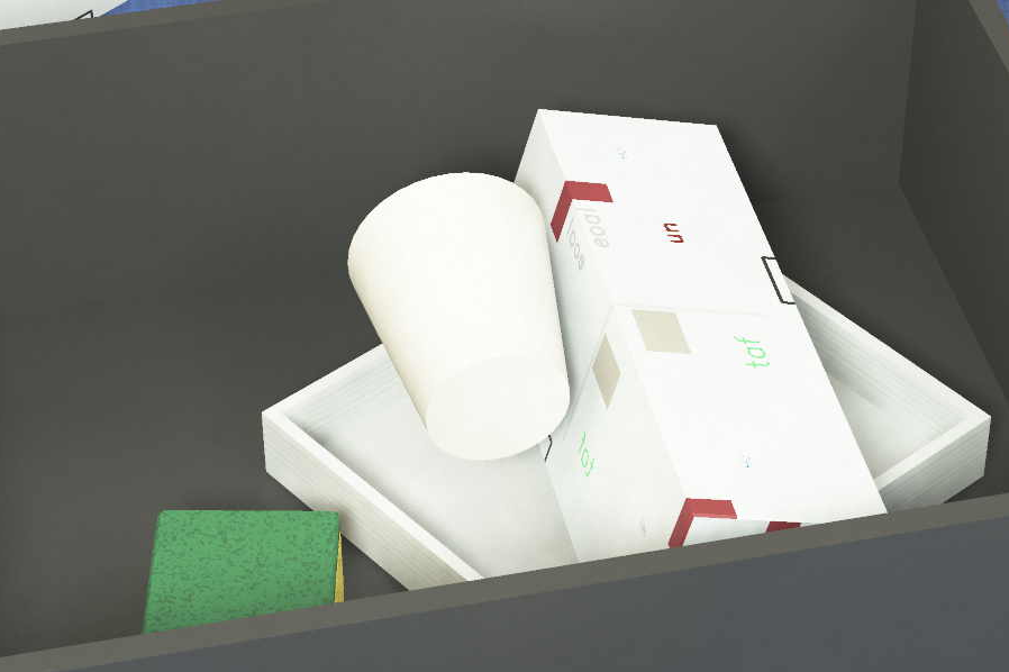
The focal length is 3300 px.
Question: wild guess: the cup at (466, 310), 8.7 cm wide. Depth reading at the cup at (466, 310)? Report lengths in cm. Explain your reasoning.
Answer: True size ≈ 5.9 cm
Edges: (390, 356), (552, 275)
Size in pixels = √((552 - 390)² + (356 - 275)²) = 181 px
Depth = focal length × true size / size in pixels = 3300 × 5.9 / 181 = 107.6 cm
